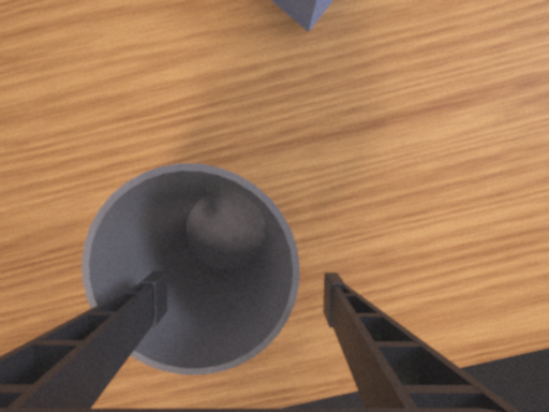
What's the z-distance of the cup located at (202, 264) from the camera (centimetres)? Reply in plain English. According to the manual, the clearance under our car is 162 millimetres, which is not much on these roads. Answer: Looks like 22.4 centimeters.
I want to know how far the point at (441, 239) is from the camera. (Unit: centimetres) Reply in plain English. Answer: Estimated at 23.1 centimeters.
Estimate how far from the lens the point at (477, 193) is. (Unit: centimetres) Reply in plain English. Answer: About 22.8 centimeters.
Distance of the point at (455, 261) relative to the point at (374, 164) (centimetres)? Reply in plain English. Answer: ~9.6 centimeters
